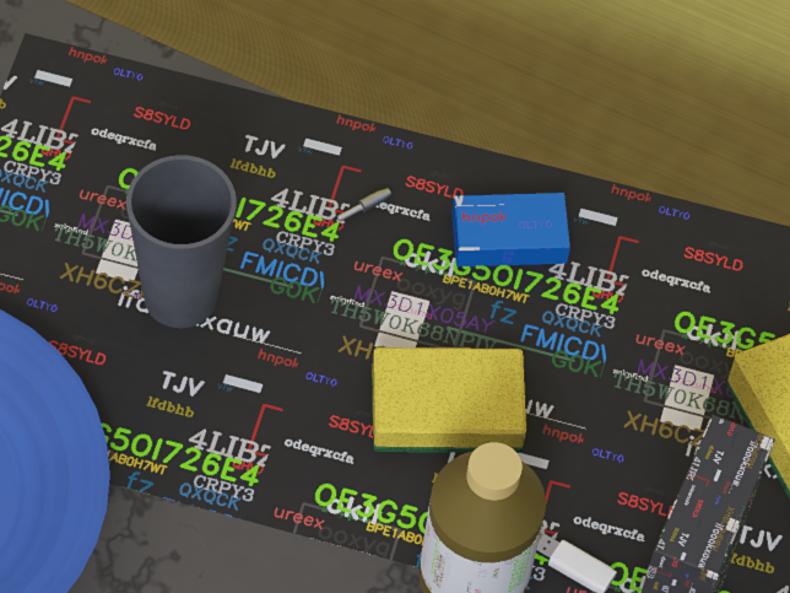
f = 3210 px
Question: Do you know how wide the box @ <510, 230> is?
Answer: 5 cm

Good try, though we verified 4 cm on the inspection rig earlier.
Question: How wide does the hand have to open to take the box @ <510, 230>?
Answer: 4 cm

